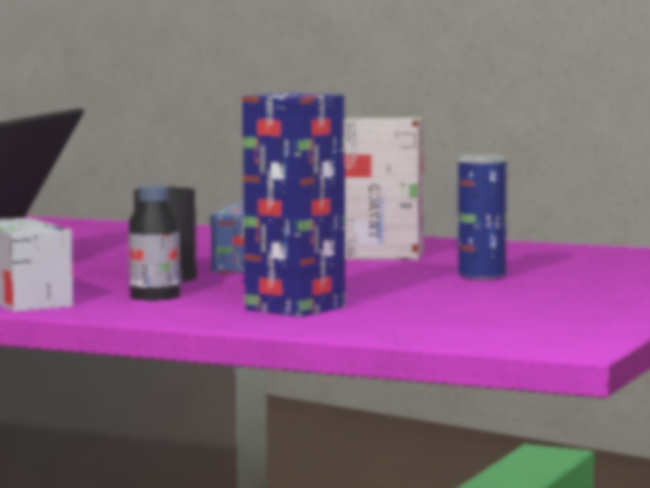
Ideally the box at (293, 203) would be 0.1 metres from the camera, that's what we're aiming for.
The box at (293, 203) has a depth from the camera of 1.78 metres.
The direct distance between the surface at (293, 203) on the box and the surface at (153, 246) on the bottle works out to 0.19 metres.
